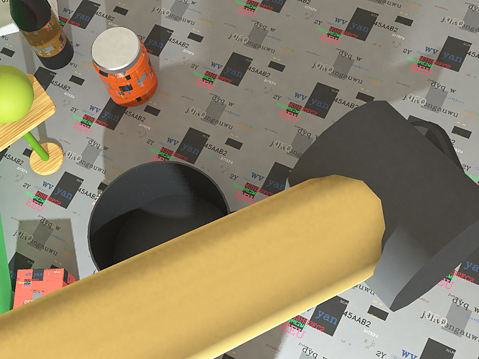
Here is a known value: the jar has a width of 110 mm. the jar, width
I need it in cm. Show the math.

Actual span = 11.0 cm (given)
There's nothing to calculate: the width is 11.0 cm.
